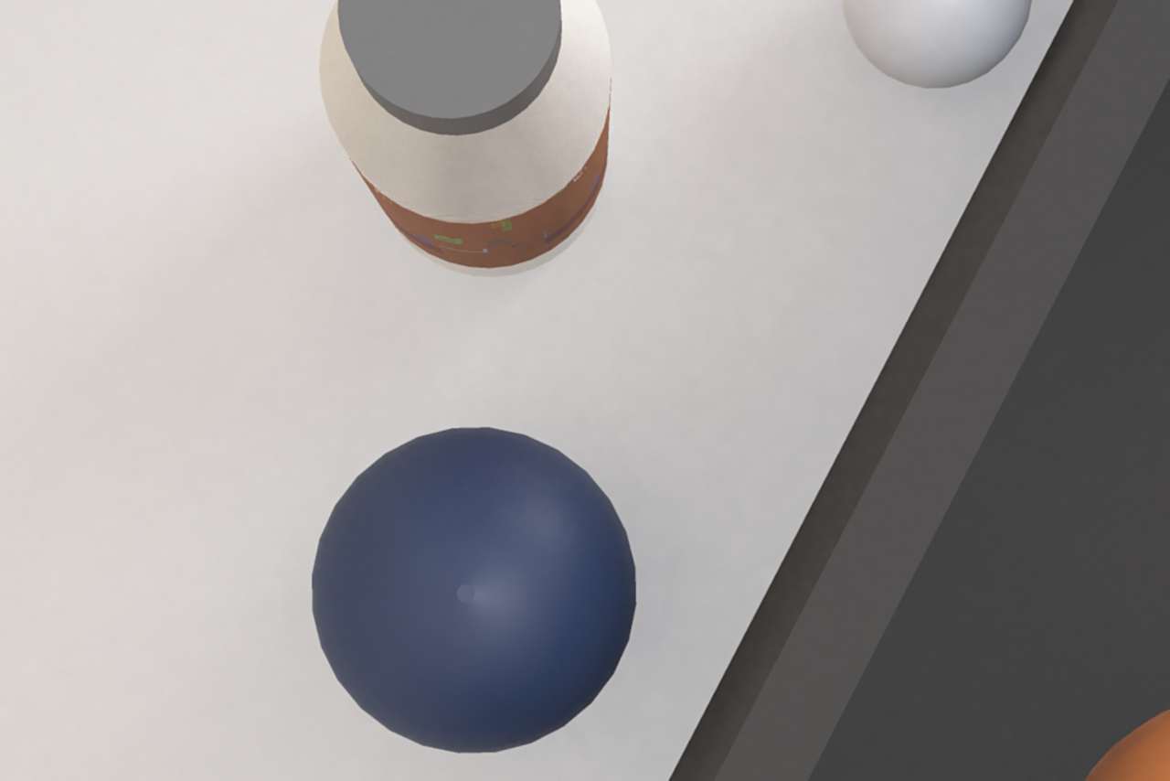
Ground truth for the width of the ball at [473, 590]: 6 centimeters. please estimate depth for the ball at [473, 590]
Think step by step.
Real span = 6.0 cm (from the question)
Edge pixels: (312, 590), (635, 590)
Apparent span = 635 - 312 = 323 px
Focal length ~ 2220 px
Distance = focal length * real span / apparent span = 2220 * 6.0 / 323 = 41.2 cm
